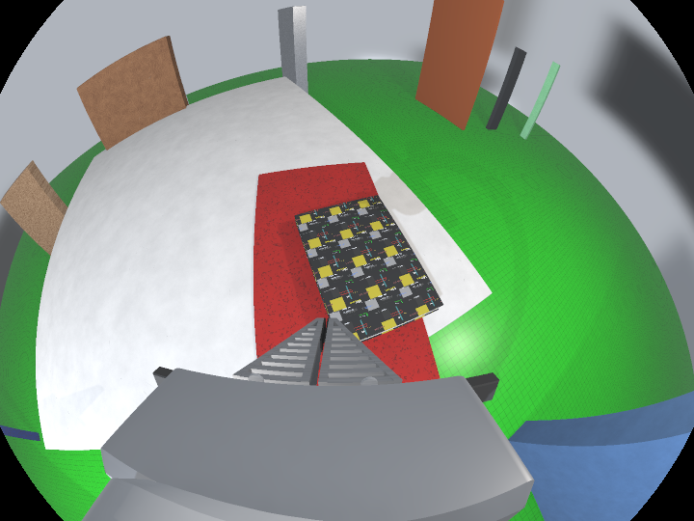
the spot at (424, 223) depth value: 0.455 m
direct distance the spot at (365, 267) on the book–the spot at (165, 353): 0.366 m
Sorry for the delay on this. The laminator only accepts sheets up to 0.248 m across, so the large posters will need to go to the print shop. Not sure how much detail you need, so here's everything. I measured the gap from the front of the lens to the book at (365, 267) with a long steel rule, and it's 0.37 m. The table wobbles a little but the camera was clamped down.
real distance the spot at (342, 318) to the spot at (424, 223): 0.258 m
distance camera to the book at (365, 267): 0.37 m
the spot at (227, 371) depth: 0.296 m
